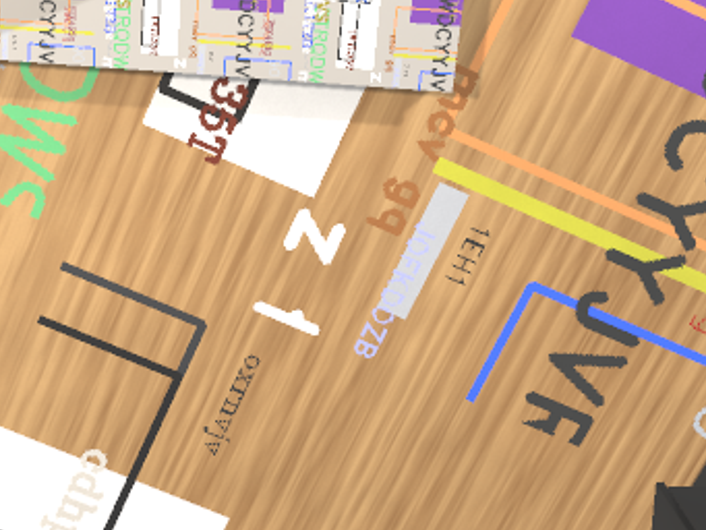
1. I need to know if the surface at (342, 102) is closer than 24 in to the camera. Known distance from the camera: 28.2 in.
no
